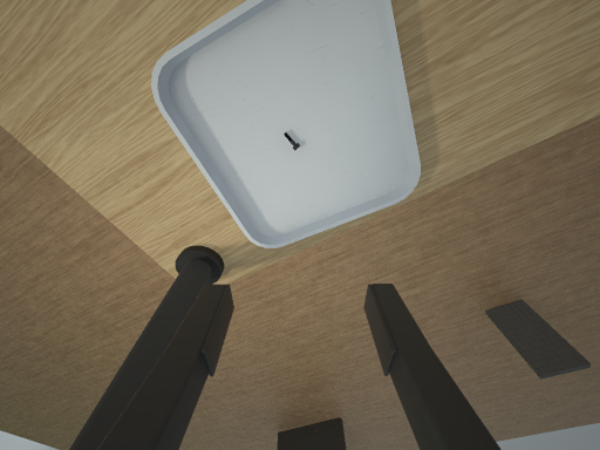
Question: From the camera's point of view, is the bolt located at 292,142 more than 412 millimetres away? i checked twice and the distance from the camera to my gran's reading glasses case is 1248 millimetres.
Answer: No.

